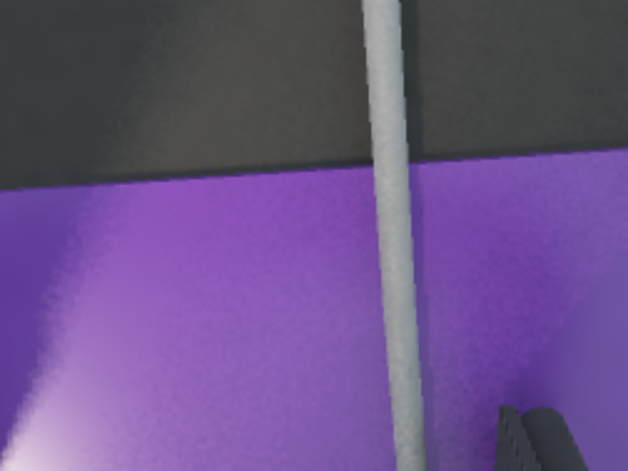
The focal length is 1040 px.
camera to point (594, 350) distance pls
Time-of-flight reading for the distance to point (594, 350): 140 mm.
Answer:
140 mm
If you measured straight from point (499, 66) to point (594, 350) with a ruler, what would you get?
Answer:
41 mm
